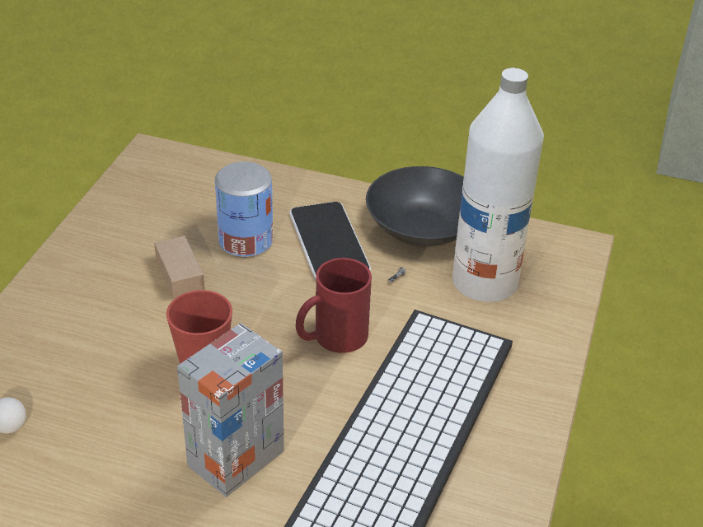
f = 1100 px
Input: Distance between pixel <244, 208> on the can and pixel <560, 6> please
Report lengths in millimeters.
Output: approx. 2852 mm
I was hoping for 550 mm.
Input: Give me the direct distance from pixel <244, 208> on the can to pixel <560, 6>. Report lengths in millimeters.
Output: approx. 2852 mm
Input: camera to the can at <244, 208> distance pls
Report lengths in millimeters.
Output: approx. 1414 mm
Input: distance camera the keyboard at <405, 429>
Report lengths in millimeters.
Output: approx. 1232 mm
